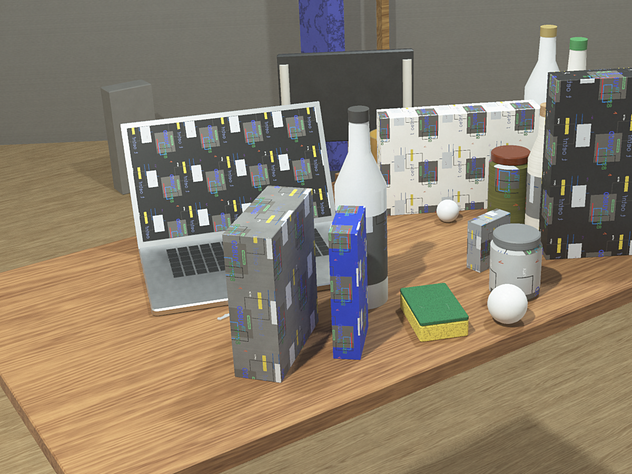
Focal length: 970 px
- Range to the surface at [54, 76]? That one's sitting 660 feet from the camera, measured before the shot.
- About 16 feet, going by the photo. Is 660 feet a typo?
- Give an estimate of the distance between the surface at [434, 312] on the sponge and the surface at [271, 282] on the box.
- 0.9 feet
